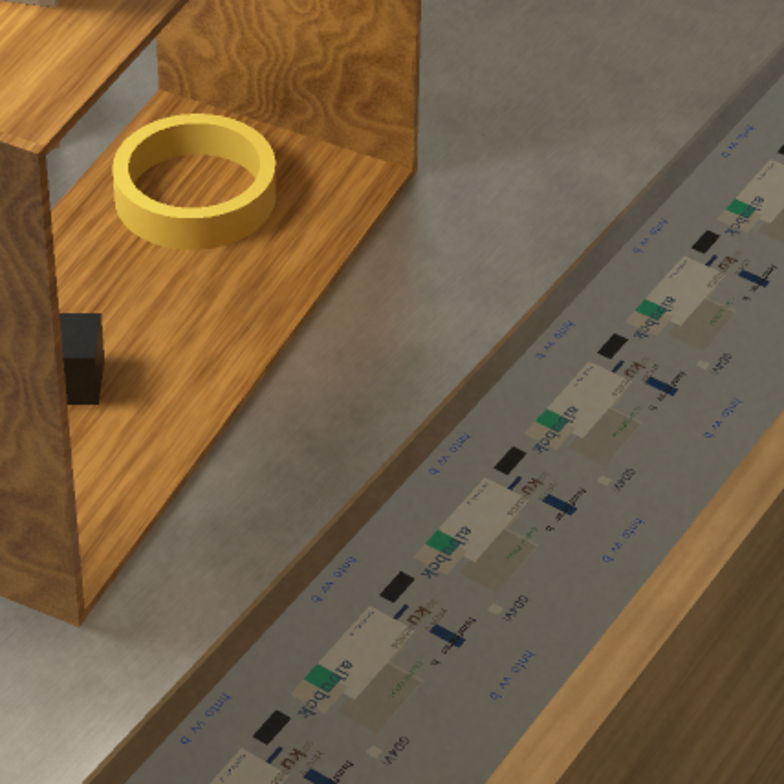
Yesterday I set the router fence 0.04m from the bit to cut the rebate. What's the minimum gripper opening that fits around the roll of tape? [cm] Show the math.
Depth ≈ 153.5 cm
Edges: (114, 182), (275, 182)
Size in the image = 275 − 114 = 161 px
Focal length ≈ 2690 px
Real size = depth × size in the image ÷ focal length = 153.5 × 161 ÷ 2690 = 9.2 cm
